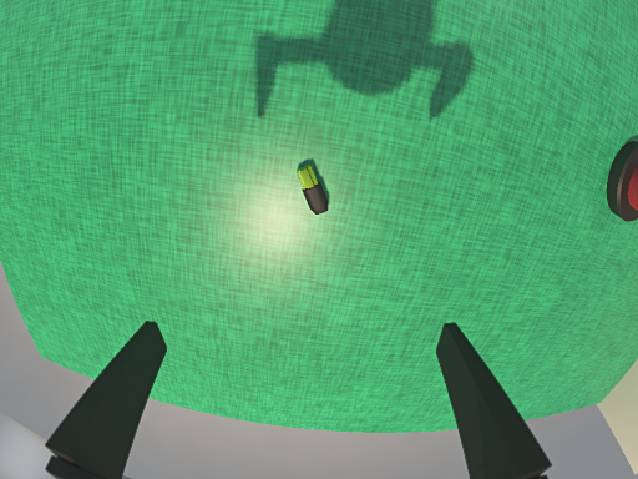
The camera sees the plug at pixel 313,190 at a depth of 23cm.
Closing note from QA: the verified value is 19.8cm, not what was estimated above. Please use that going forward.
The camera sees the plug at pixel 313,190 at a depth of 19.8cm.
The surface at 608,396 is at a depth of 37.8cm.
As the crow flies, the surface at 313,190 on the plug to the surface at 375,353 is 17.1cm.
